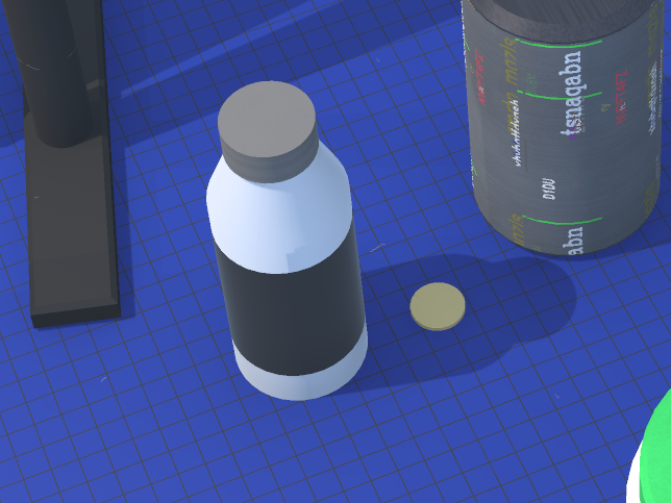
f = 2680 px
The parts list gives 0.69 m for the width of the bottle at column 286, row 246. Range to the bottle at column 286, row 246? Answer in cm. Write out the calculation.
0.69 m can't be right, so I'll go by the picture.
Actual span: about 4.4 cm
Endpoints: (215, 252), (354, 228)
Apparent span = sqrt((354 - 215)^2 + (252 - 228)^2) = 141 px
Distance from the camera = focal length * actual span / apparent span = 2680 * 4.4 / 141 = 83.6 cm
